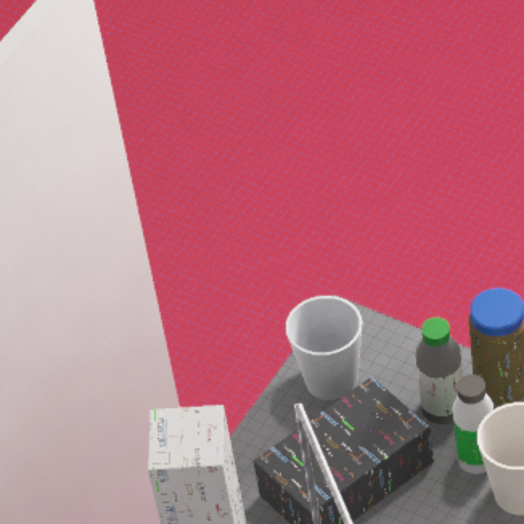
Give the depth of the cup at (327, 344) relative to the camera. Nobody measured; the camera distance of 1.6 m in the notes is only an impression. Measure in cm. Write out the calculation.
Actual span ≈ 11.3 cm
Opposite edges: (323, 296), (323, 399)
Span in the image = 399 − 296 = 103 px
Focal length ≈ 3000 px
Depth = focal length × actual span / span in the image = 3000 × 11.3 / 103 = 329.1 cm
